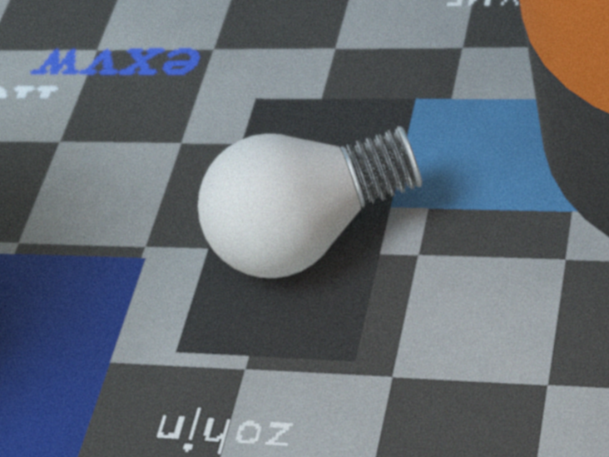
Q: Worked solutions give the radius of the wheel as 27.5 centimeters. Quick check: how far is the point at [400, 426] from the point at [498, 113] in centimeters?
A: 8.5 cm.
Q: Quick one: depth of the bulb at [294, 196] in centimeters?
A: 32.8 cm.
